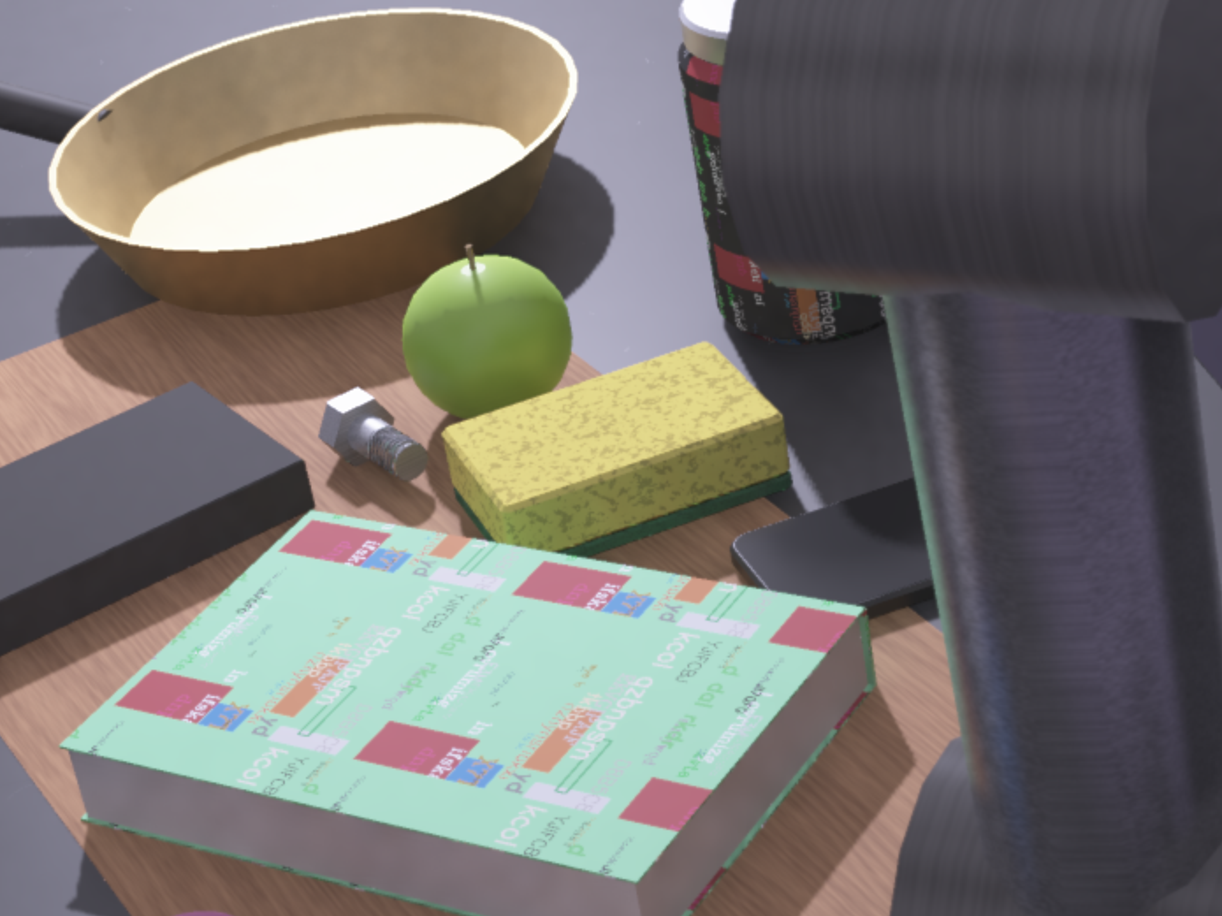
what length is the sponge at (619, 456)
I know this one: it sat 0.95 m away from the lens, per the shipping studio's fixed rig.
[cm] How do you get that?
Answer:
Distance from the camera = 95.0 cm (from the question)
Edges: (465, 509), (772, 407)
Size in pixels = √((772 − 465)² + (509 − 407)²) = 324 px
Focal length ≈ 3360 px
True size = distance from the camera × size in pixels / focal length = 95.0 × 324 / 3360 = 9.2 cm
